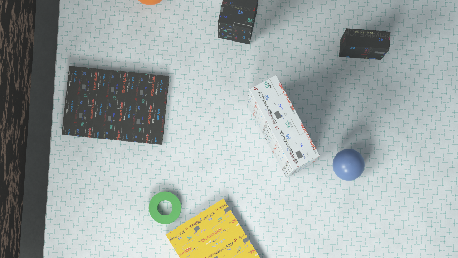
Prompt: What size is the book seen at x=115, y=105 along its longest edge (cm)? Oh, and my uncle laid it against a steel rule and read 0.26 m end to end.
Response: 26cm

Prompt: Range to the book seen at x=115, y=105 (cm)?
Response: 383cm

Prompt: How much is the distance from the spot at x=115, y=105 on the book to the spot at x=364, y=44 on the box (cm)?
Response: 67cm

